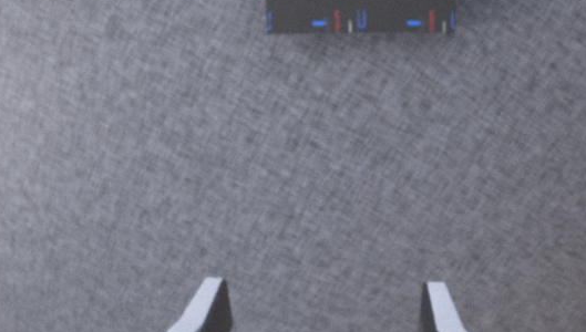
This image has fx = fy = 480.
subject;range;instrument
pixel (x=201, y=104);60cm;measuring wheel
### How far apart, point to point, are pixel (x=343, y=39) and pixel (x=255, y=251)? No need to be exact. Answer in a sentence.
Going straight from pixel (x=343, y=39) to pixel (x=255, y=251) covers 31cm.

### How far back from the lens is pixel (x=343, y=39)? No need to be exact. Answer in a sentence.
Measured from the camera, pixel (x=343, y=39) is 55cm away.

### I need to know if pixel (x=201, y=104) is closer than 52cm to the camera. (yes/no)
No.

